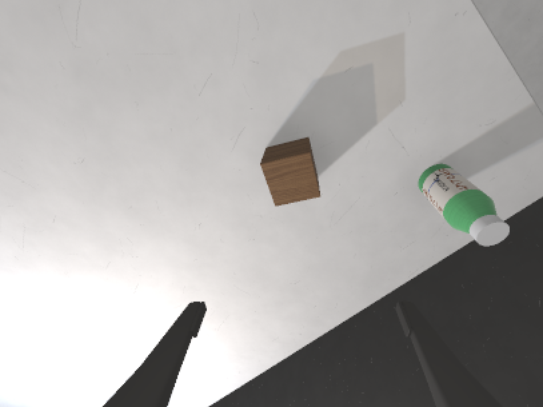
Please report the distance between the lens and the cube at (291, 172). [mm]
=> About 281 mm
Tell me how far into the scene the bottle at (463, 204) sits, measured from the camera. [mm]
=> About 239 mm
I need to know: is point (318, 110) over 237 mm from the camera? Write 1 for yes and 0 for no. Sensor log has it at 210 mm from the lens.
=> 0
